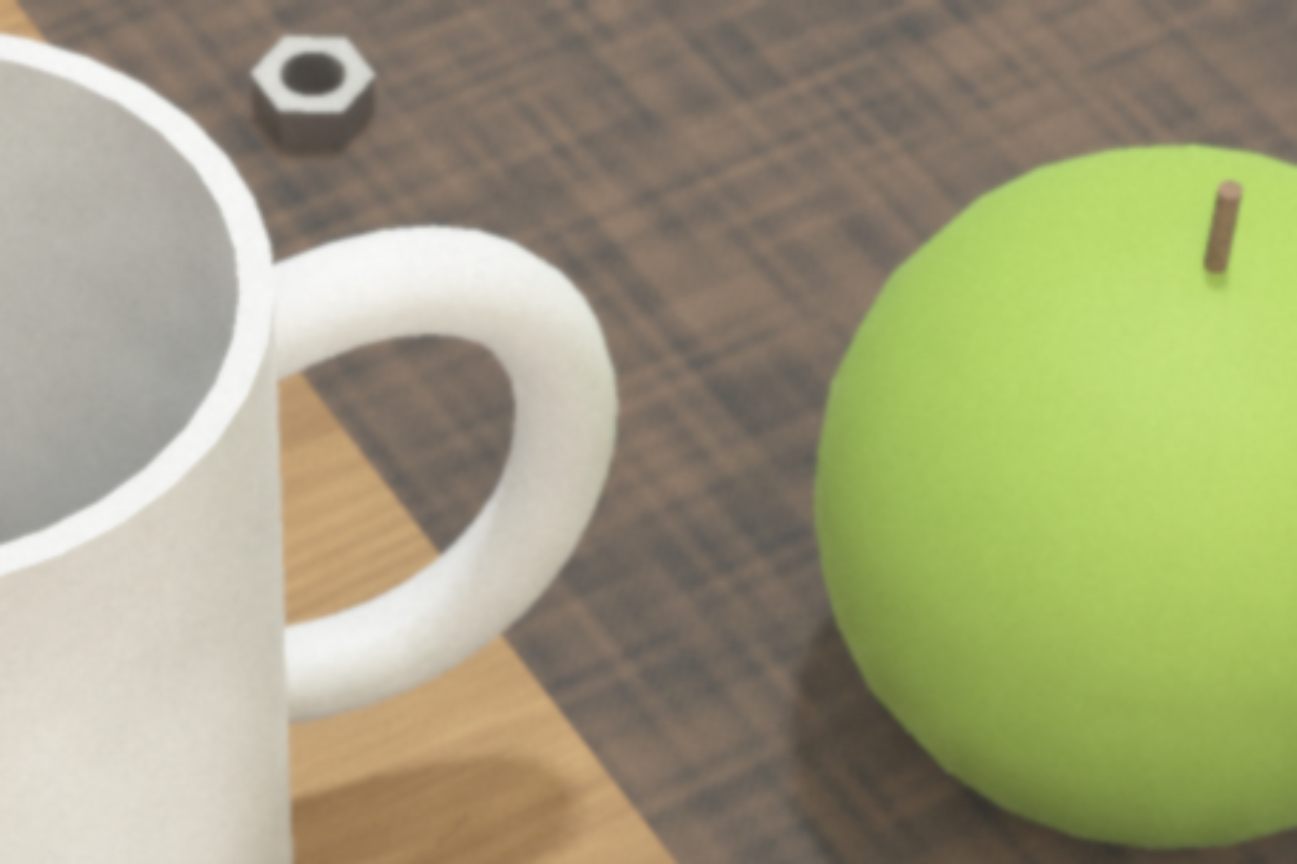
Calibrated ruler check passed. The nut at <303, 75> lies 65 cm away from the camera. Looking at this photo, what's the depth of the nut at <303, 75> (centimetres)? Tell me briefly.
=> The distance from the camera to the nut at <303, 75> is 65 cm.
